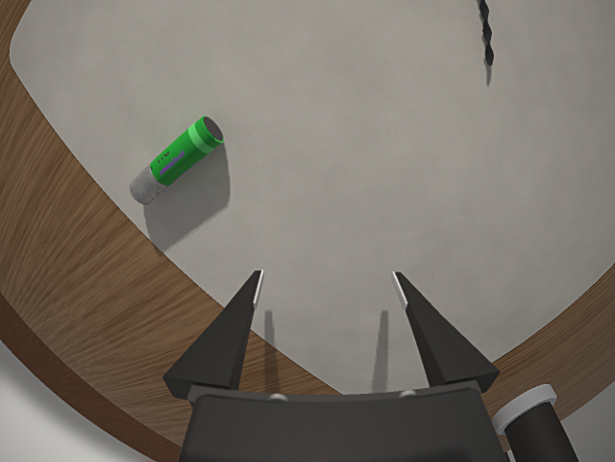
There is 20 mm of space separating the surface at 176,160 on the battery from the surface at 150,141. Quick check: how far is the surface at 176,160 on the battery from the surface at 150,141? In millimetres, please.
I get 20 mm.
